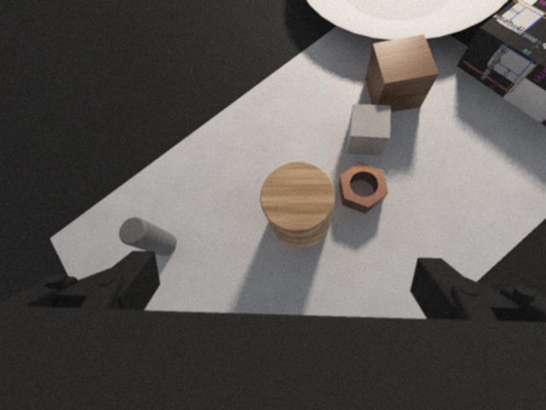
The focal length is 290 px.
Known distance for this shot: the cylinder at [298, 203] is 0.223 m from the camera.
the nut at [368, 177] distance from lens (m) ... 0.283
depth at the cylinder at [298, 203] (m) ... 0.223
